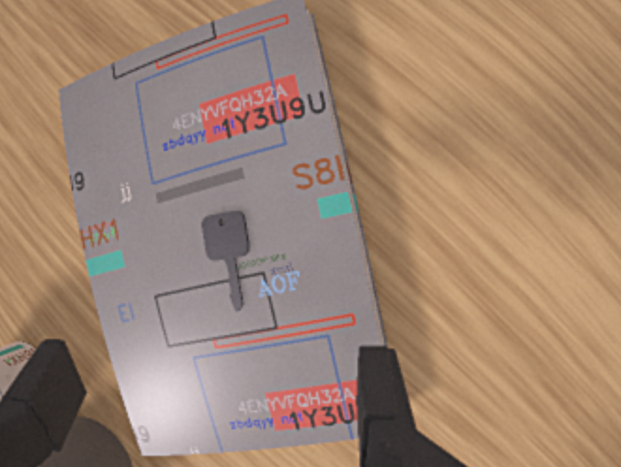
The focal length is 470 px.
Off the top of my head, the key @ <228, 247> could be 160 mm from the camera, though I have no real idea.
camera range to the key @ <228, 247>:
248 mm.
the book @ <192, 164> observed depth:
254 mm.
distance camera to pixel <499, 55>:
246 mm.
